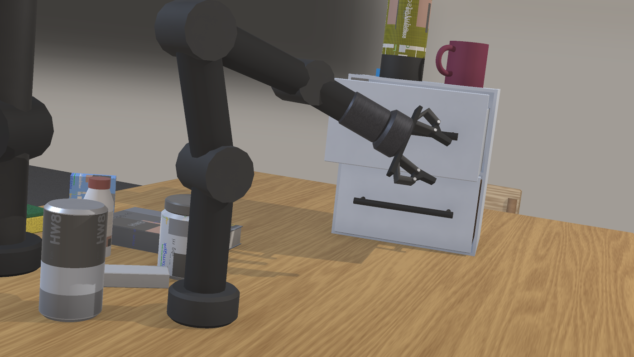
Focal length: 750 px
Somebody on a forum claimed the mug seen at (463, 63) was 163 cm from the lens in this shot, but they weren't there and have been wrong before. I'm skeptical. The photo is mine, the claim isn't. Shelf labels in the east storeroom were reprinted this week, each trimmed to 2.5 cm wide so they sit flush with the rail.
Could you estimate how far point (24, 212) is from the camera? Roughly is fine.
95 cm

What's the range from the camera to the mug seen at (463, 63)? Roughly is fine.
130 cm

